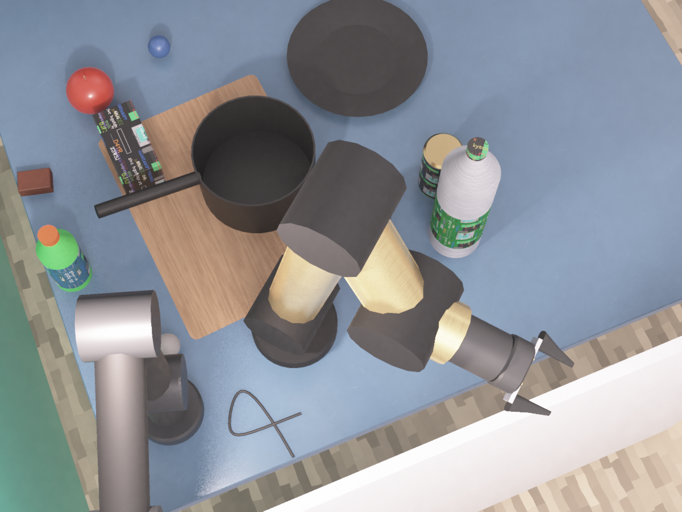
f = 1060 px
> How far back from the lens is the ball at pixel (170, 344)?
roughly 1.65 metres
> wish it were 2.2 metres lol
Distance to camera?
roughly 1.65 metres
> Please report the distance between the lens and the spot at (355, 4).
roughly 1.92 metres
